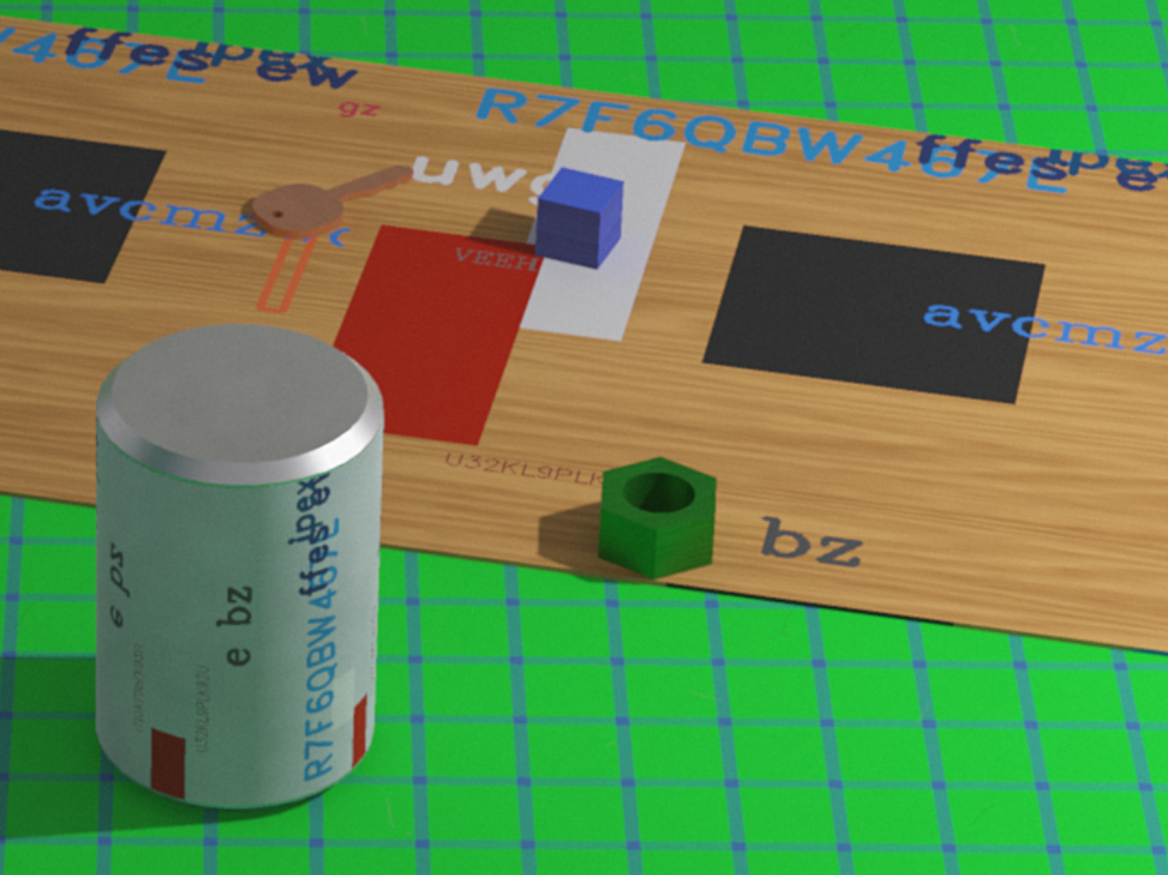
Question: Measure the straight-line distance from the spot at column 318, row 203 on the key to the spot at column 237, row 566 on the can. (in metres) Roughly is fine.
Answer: ~0.3 meters

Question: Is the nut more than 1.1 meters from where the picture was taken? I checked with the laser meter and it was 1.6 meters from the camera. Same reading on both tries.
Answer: Yes

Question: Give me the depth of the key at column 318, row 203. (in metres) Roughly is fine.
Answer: ~1.8 meters

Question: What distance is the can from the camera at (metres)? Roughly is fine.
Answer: ~1.5 meters

